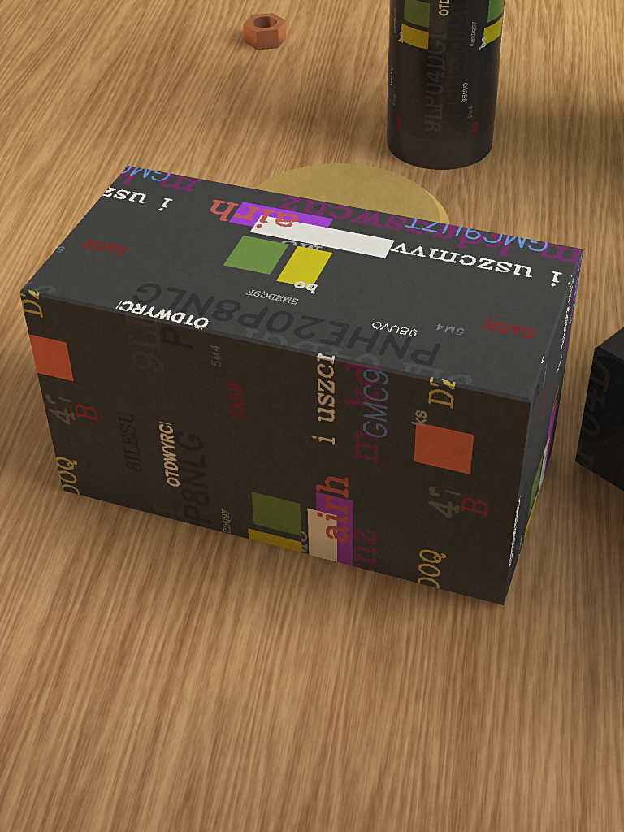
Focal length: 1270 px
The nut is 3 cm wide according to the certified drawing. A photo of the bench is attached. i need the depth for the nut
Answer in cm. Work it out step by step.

Actual span ≈ 3.0 cm, as given
Endpoints: (244, 32), (285, 30)
Span in the image = √((285 - 244)² + (32 - 30)²) = 41 px
Distance = focal length · actual span / span in the image = 1270 · 3.0 / 41 = 92.9 cm
